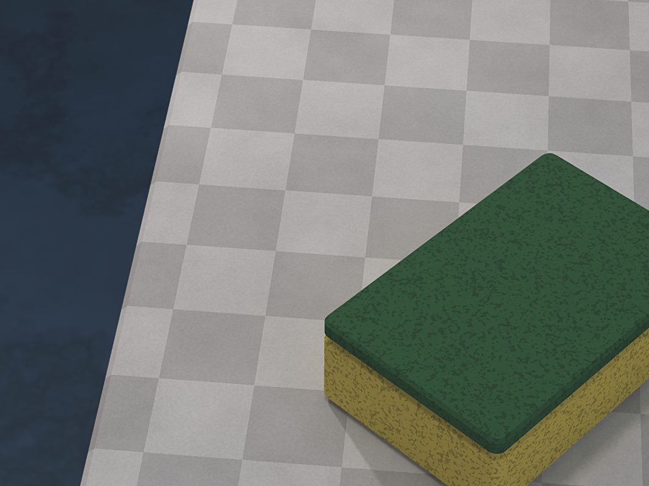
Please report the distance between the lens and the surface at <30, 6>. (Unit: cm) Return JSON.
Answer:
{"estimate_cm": 172.6}
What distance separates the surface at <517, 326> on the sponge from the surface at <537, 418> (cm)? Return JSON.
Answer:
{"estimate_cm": 3.2}
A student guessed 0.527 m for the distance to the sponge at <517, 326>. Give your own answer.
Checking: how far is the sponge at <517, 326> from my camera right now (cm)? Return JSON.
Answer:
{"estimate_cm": 54.9}
